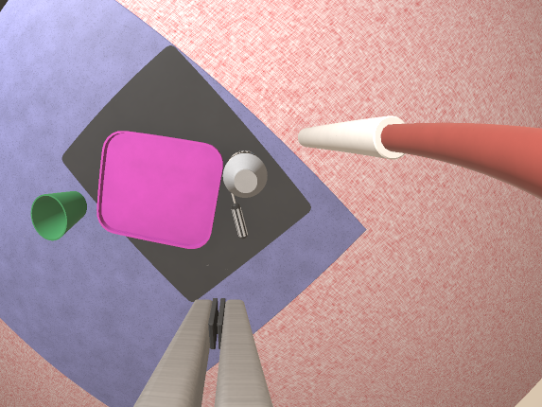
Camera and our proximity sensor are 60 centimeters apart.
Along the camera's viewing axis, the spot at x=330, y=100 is 134 centimeters out.
